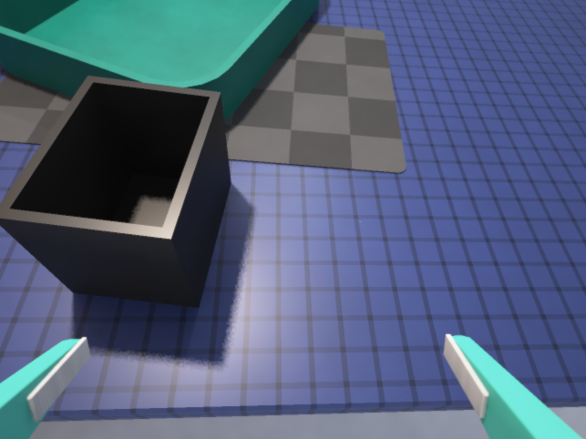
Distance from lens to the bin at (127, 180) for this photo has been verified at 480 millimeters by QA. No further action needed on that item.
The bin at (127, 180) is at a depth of 480 millimeters.
